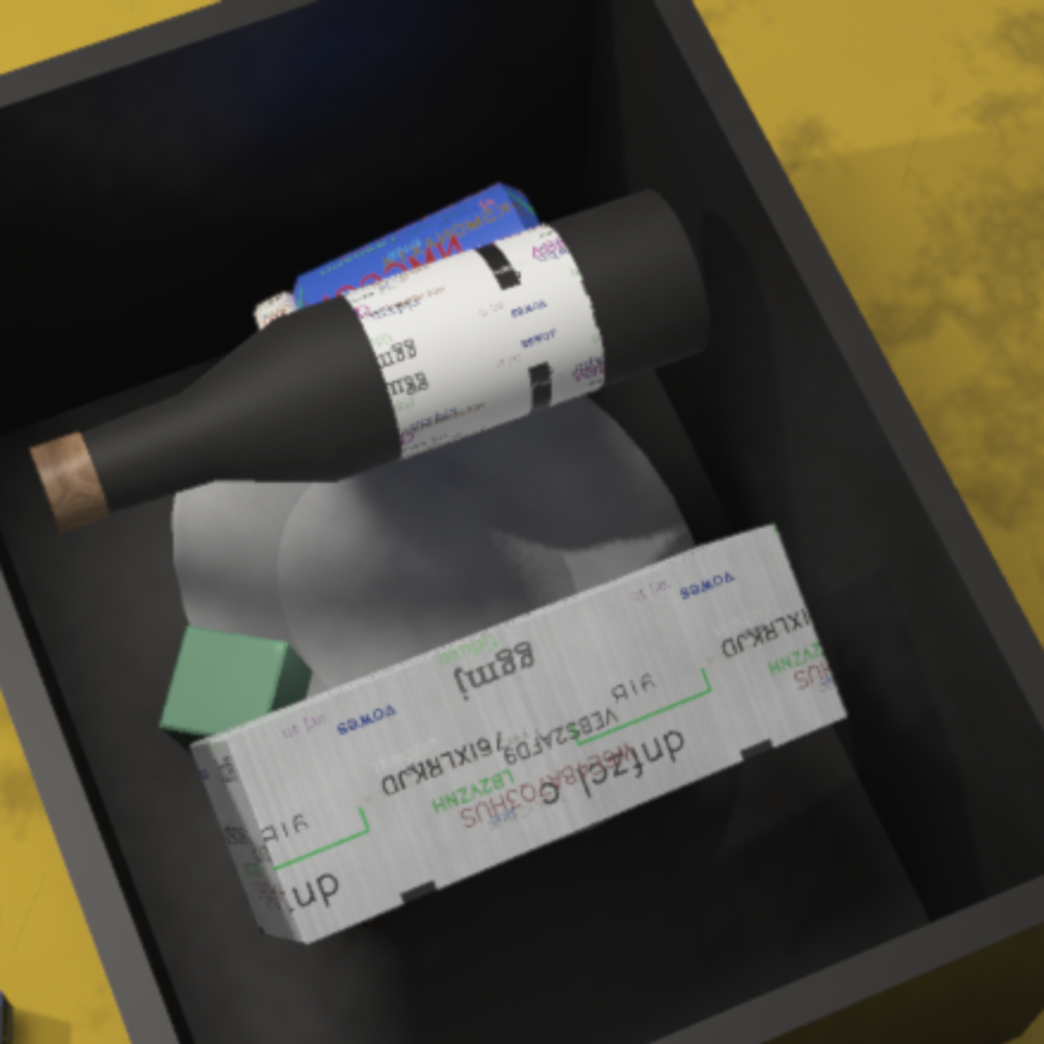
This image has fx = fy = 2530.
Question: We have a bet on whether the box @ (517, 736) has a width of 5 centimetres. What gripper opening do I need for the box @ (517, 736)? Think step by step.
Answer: Depth: about 80.4 cm
Edges: (480, 631), (559, 835)
Size in pixels = sqrt((559 - 480)^2 + (835 - 631)^2) = 219 px
True size = depth * size in pixels / focal length = 80.4 * 219 / 2530 = 7.0 cm
